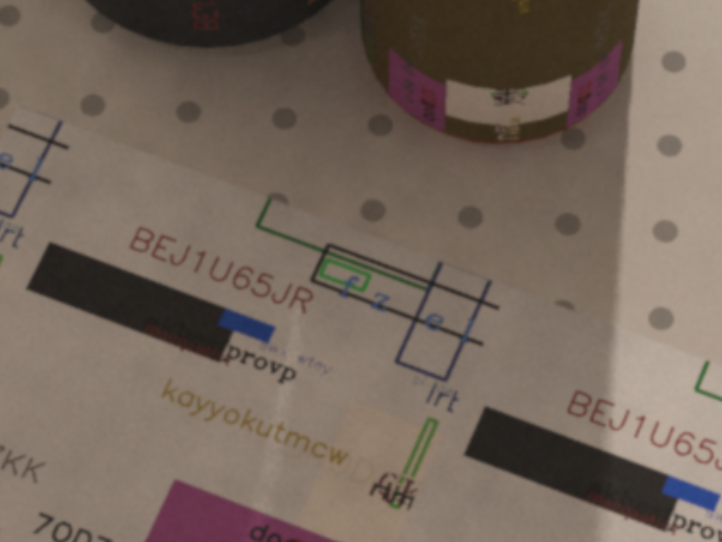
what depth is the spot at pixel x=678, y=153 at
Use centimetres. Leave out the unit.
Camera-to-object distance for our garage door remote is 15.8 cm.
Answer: 96.8
